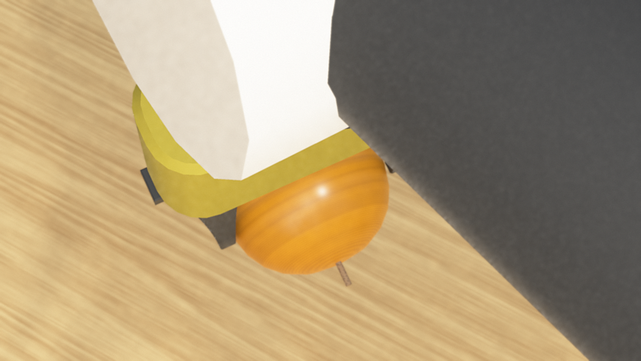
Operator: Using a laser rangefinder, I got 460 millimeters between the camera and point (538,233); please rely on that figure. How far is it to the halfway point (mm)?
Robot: 230 millimeters
